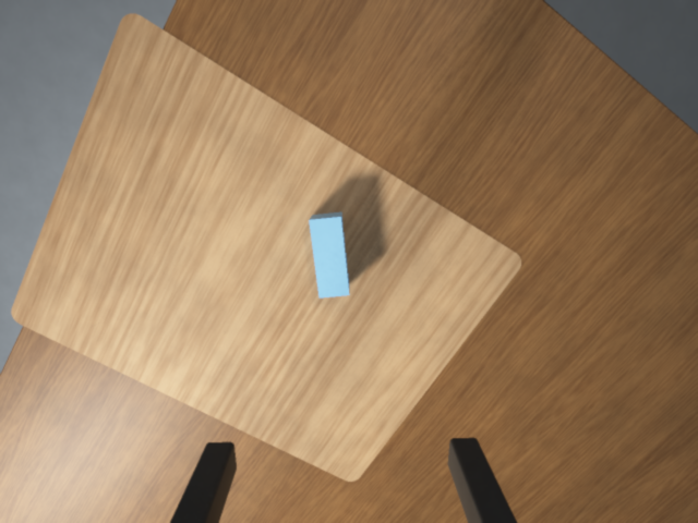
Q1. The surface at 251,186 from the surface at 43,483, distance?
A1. 0.413 m

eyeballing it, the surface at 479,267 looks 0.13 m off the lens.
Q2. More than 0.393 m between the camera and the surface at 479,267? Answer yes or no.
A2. no

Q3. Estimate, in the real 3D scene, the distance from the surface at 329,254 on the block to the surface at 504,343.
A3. 0.197 m

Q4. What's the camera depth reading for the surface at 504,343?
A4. 0.36 m

